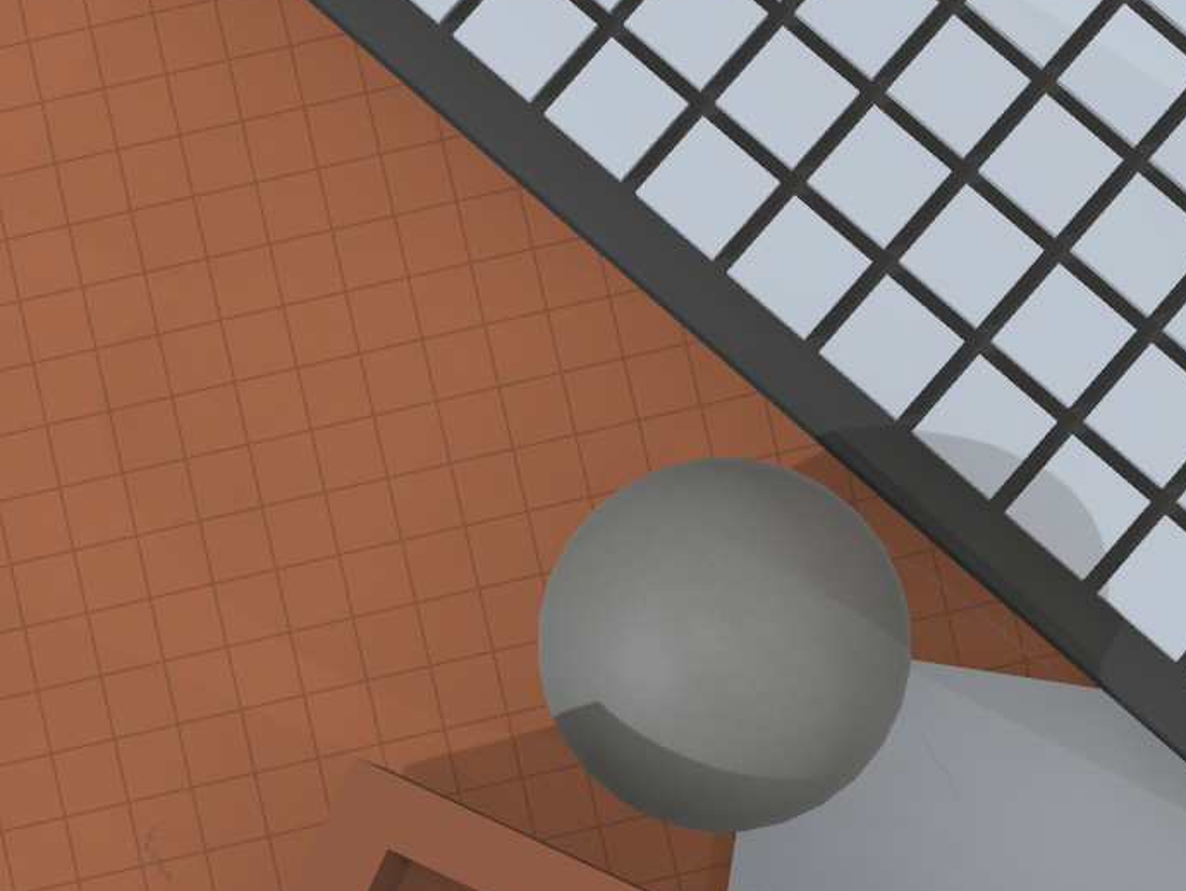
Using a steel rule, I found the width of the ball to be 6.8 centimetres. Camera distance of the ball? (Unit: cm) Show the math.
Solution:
Actual size = 6.8 cm (as stated)
Edge pixels: (538, 645), (910, 645)
Size in the image = 910 - 538 = 372 px
Focal length ≈ 4220 px
Depth = focal length × actual size / size in the image = 4220 × 6.8 / 372 = 77.1 cm
